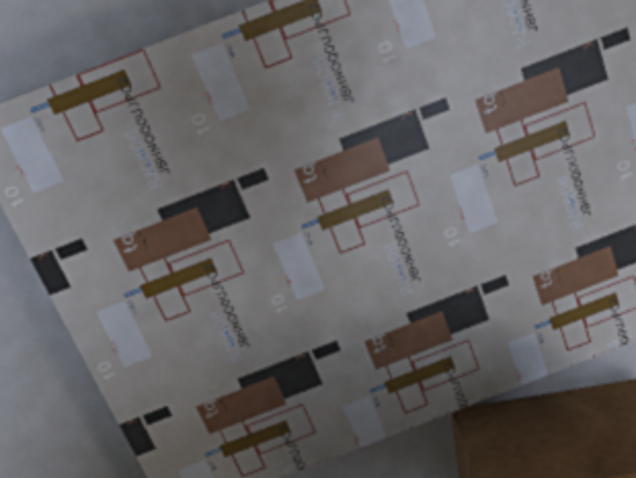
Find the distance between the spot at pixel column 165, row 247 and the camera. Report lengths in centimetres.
23.8 centimetres or so.
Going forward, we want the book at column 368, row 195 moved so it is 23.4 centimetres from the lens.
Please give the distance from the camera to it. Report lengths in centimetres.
It's roughly 23.5 centimetres from the lens.
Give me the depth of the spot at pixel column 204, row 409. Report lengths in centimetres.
Approximately 24.6 centimetres.
